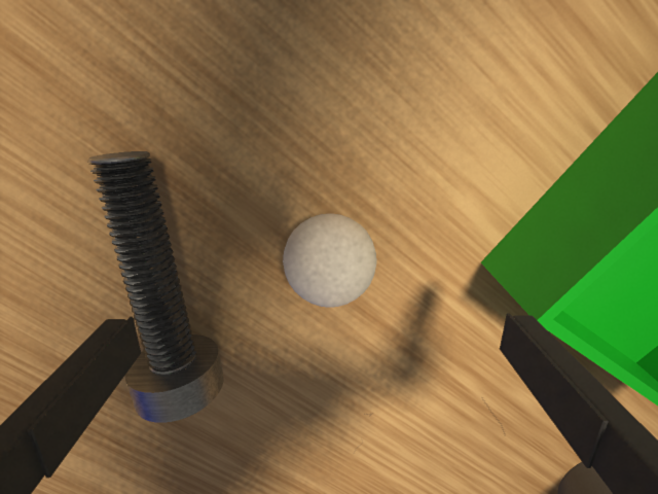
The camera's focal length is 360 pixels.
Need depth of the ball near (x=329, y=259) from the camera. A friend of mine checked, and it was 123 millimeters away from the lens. 123 millimeters
